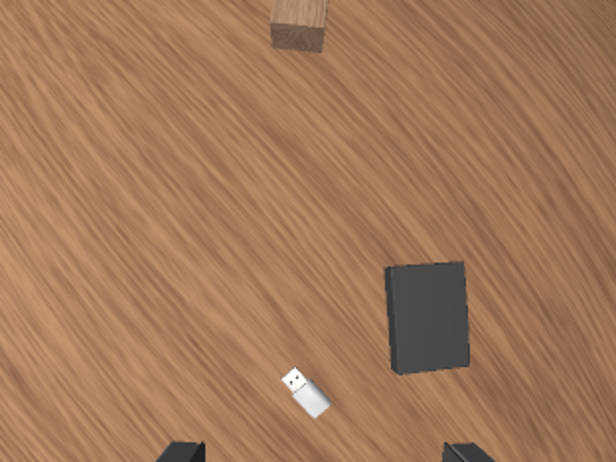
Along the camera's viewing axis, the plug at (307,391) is 26 cm out.
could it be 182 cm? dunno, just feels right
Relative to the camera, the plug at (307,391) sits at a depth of 26 cm.
